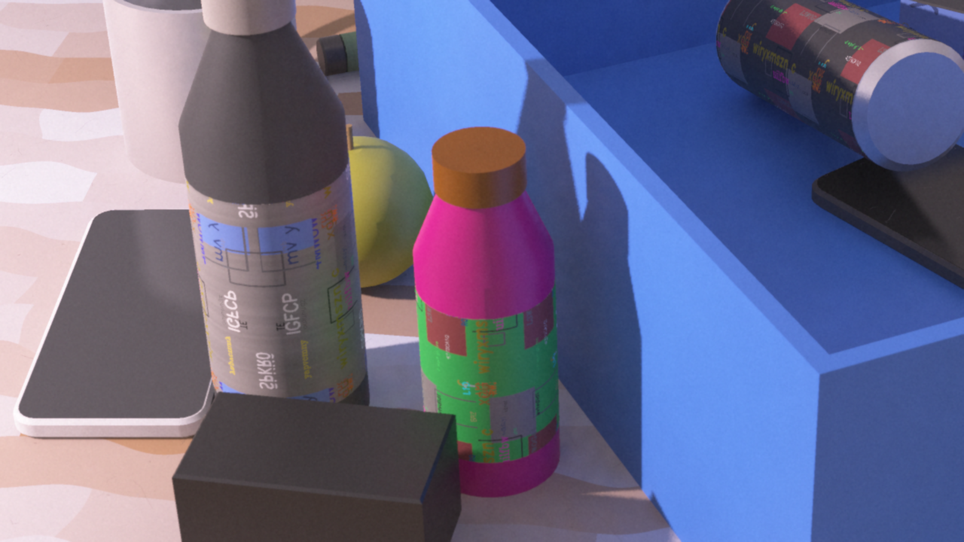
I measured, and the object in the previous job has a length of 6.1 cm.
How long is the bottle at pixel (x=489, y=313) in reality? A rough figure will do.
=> ~13 cm
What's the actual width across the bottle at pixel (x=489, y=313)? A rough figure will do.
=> ~5 cm
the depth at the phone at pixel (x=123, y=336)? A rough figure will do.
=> ~80 cm
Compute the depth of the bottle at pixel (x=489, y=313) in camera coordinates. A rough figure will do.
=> ~68 cm
